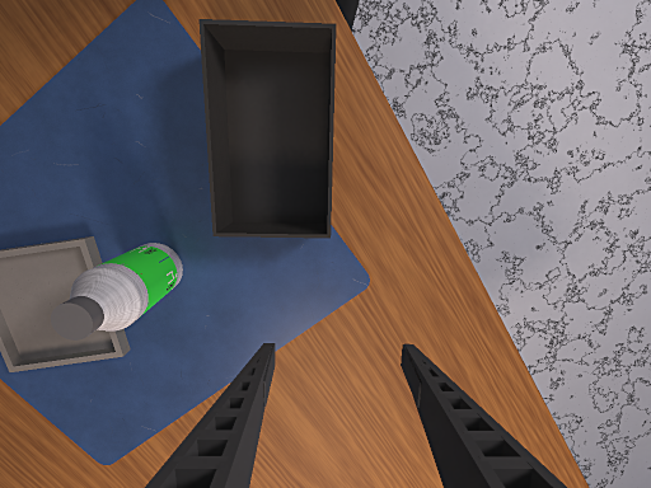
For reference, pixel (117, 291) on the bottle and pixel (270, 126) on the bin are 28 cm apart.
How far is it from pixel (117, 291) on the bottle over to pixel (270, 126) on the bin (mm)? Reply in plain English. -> Straight line: 280 mm.
